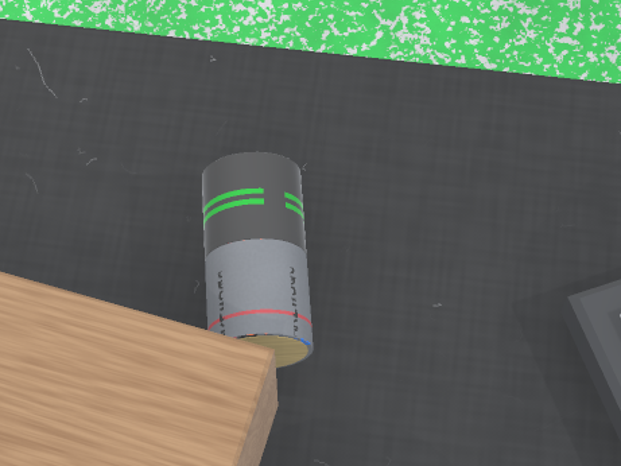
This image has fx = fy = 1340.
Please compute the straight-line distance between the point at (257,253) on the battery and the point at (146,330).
roughly 4 cm
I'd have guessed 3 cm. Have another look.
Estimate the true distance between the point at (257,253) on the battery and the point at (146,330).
roughly 4 cm
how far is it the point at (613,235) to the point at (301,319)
roughly 9 cm
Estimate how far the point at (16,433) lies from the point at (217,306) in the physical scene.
roughly 6 cm
